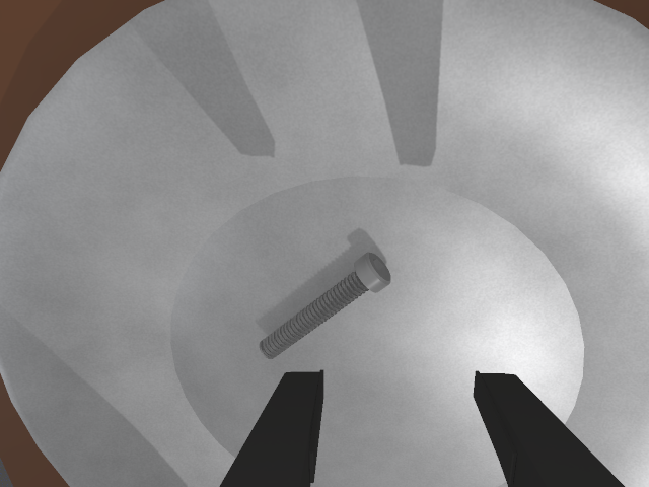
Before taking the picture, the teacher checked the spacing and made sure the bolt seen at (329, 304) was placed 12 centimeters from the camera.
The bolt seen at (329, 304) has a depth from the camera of 12 centimeters.
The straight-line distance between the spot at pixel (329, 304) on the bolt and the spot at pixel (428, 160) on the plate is 4.5 centimeters.
